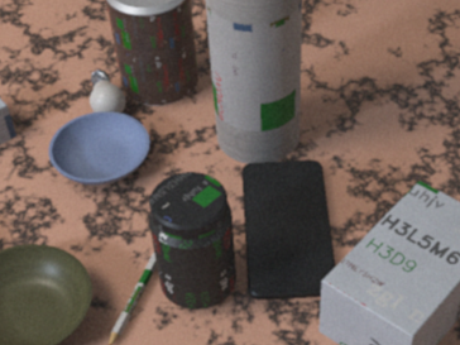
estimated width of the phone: 7cm.
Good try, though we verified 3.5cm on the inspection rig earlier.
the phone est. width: 3.5cm.
